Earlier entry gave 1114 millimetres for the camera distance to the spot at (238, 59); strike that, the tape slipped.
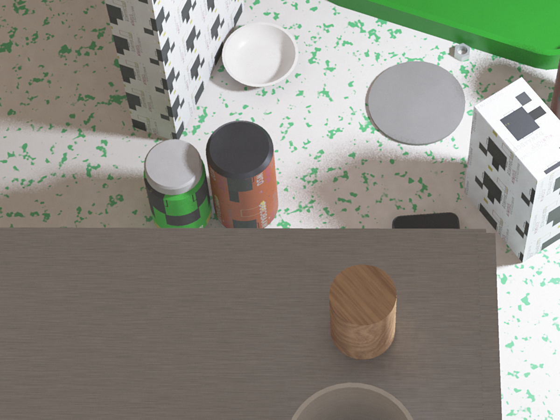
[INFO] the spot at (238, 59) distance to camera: 1892 millimetres
